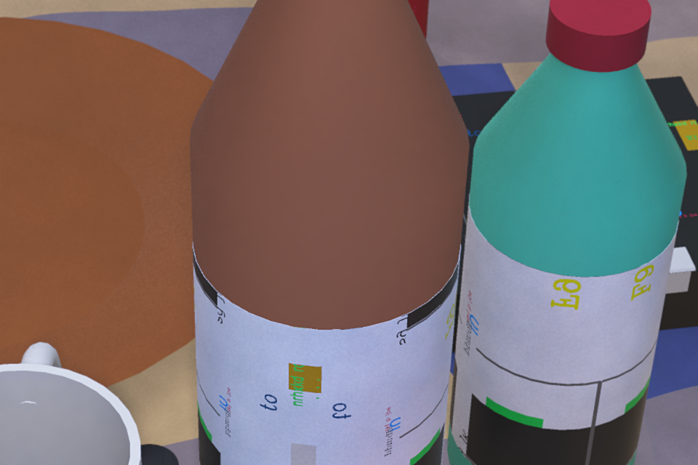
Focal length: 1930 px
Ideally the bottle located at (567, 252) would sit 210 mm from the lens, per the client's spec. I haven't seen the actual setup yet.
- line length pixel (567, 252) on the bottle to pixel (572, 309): 24 mm
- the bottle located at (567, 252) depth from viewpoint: 587 mm
